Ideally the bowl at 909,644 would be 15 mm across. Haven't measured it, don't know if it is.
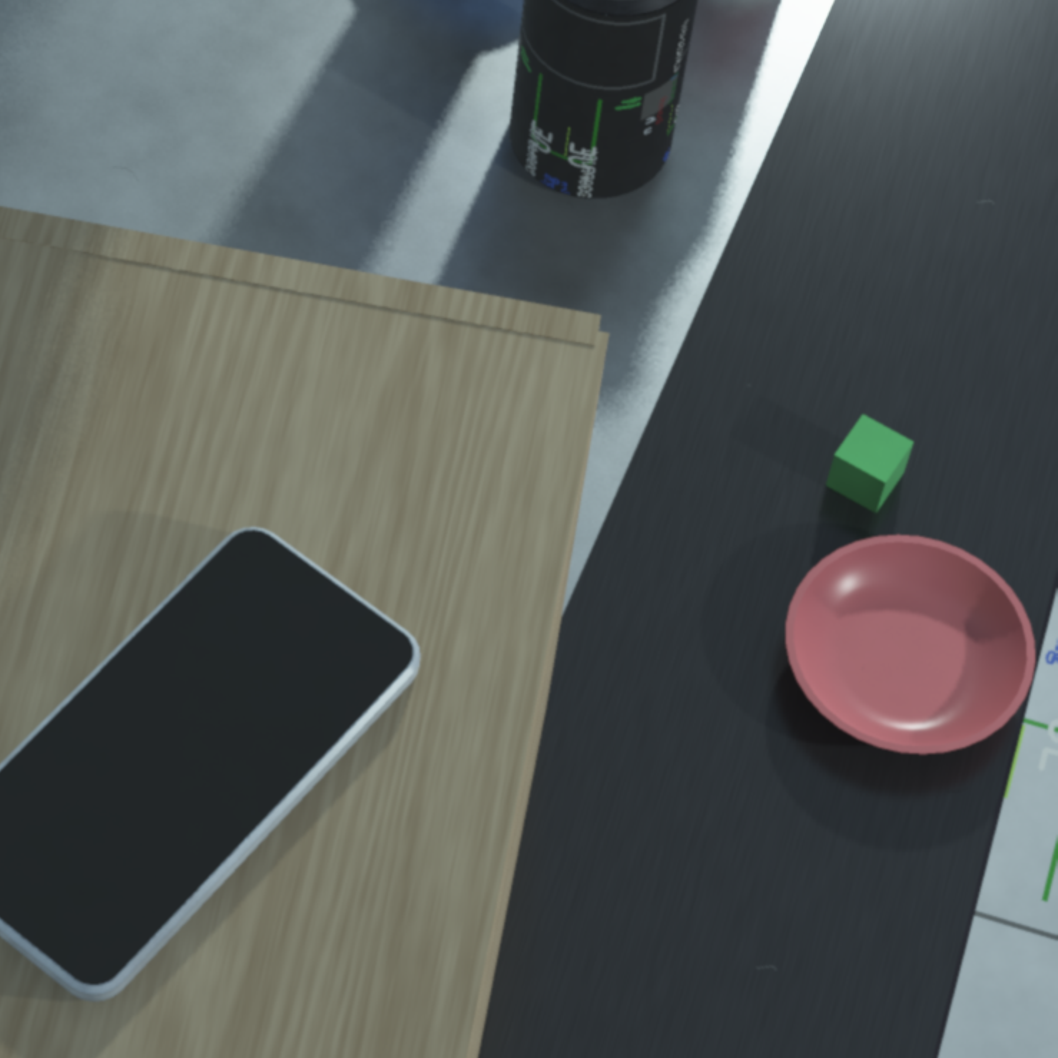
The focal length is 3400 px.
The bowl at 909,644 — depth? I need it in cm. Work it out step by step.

True size ~ 9.1 cm
Edge pixels: (786, 644), (1034, 644)
Size in pixels = 1034 - 786 = 248 px
Distance = focal length * true size / size in pixels = 3400 * 9.1 / 248 = 124.8 cm
